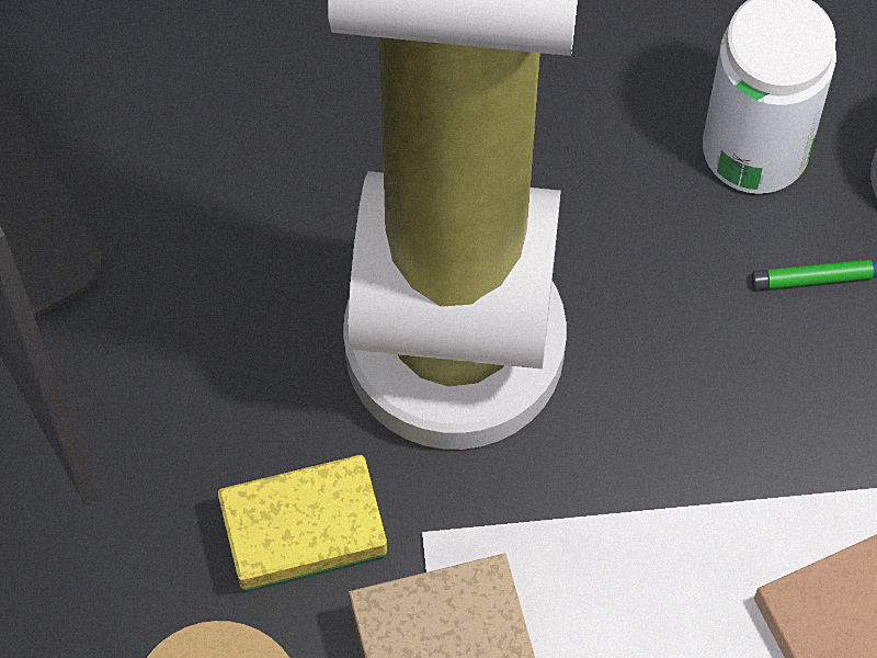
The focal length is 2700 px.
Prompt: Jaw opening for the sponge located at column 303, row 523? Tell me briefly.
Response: The sponge located at column 303, row 523 has a width of 0.06 m.

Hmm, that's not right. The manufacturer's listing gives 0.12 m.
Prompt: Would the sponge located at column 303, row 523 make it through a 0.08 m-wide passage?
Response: No

